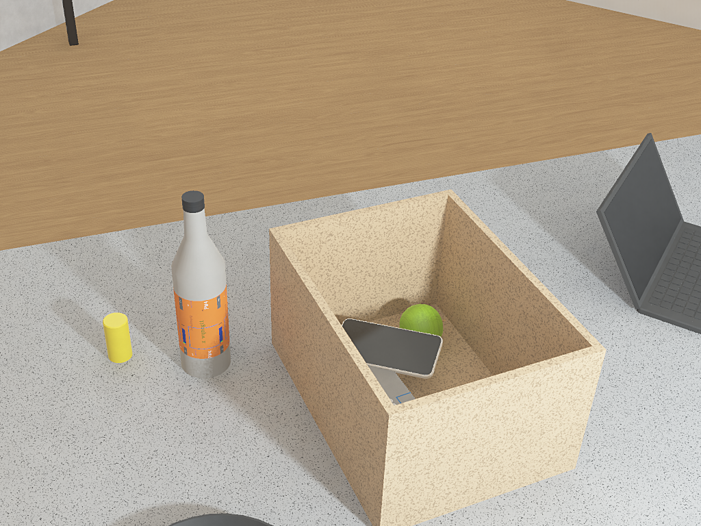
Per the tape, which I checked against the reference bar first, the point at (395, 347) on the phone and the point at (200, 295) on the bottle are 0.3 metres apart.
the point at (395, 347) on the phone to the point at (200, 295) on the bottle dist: 0.3 metres
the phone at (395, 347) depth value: 1.39 metres
